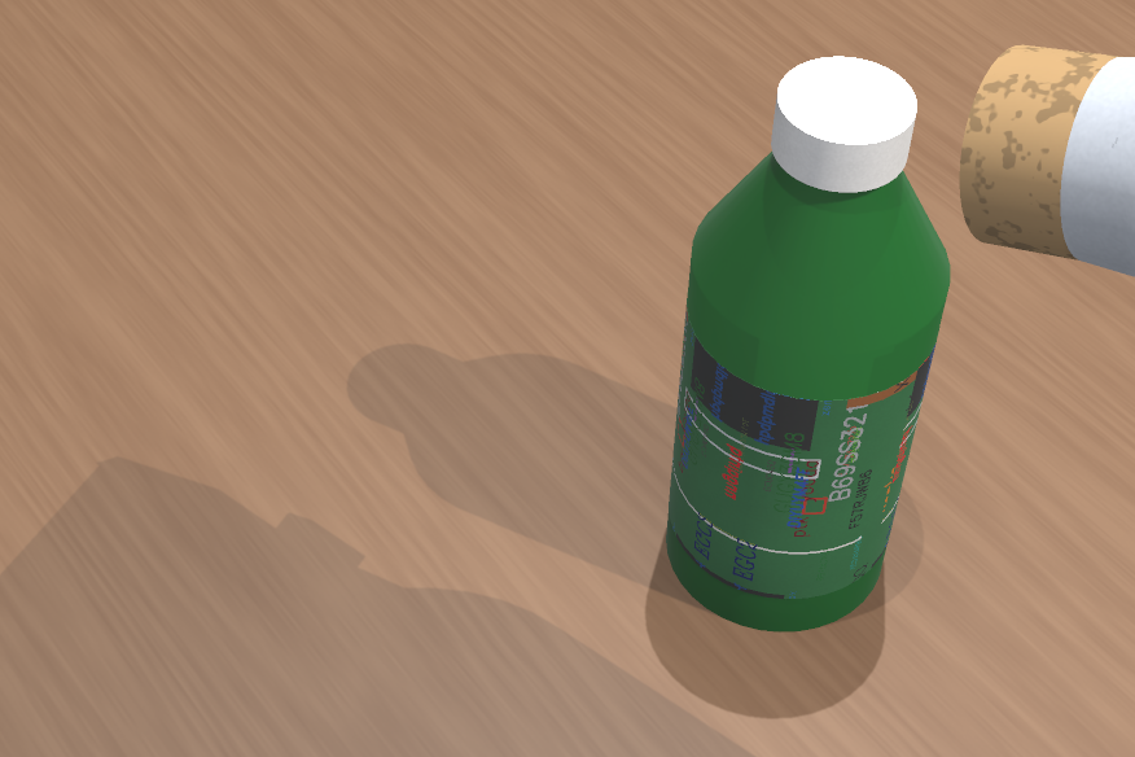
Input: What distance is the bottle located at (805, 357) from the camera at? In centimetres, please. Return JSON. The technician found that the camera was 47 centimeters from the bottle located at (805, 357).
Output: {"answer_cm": 47}
